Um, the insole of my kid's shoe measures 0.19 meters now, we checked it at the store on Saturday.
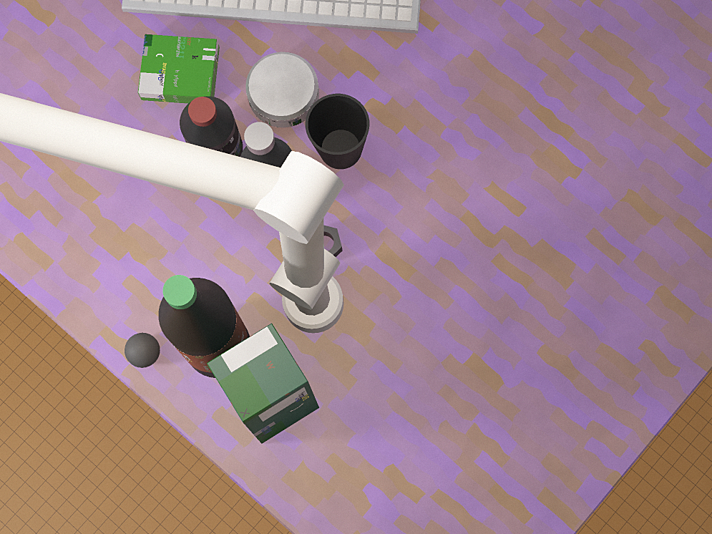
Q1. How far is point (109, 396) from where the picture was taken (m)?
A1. About 2.32 meters

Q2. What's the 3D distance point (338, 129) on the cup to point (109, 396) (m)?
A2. About 0.79 meters

